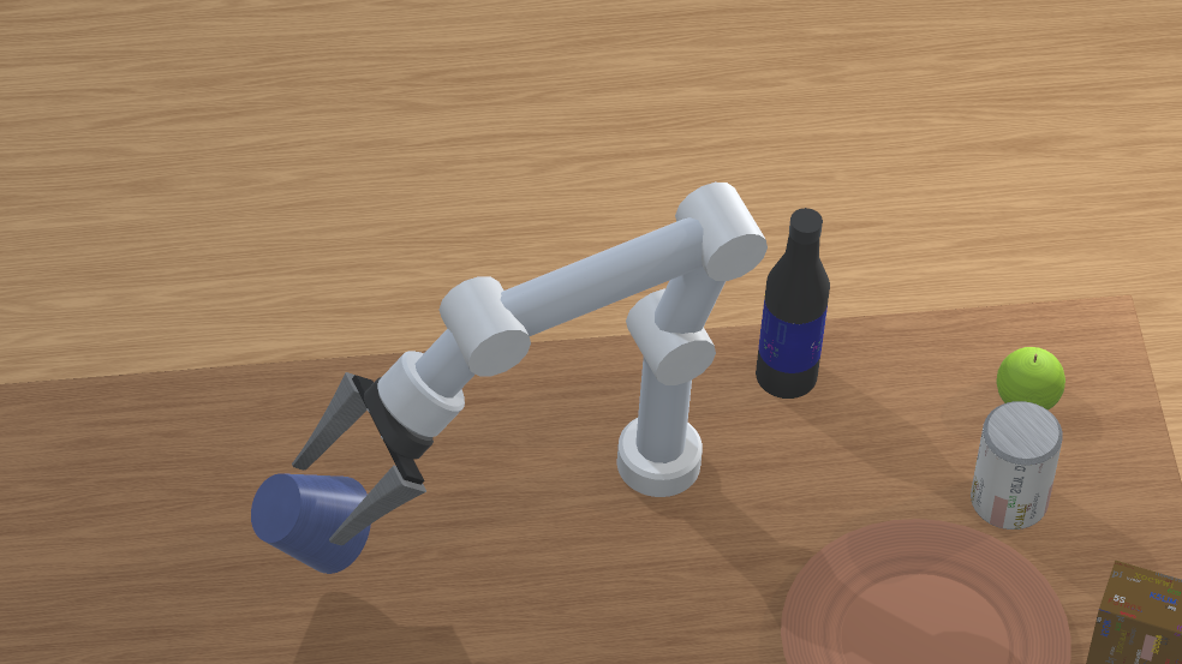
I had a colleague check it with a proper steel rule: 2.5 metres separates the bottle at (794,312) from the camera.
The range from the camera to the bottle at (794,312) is 2.5 metres.
